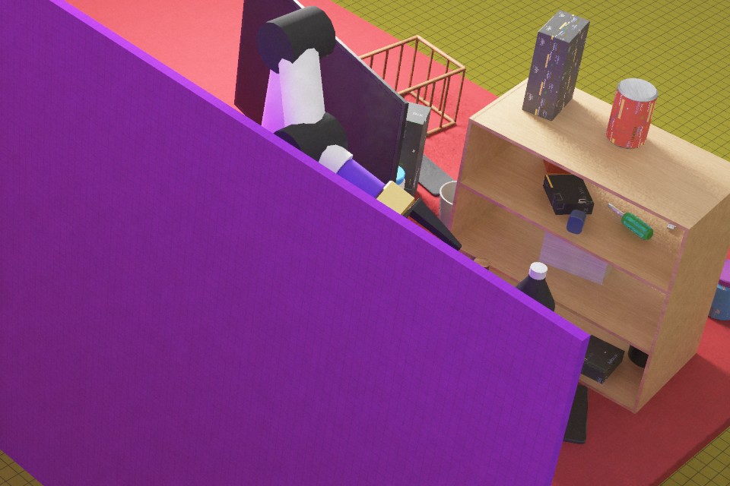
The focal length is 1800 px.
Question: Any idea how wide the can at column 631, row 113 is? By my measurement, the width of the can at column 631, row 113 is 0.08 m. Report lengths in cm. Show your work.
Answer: Physical size = 8.0 cm (as stated)
There's nothing to calculate: the width is 8.0 cm.
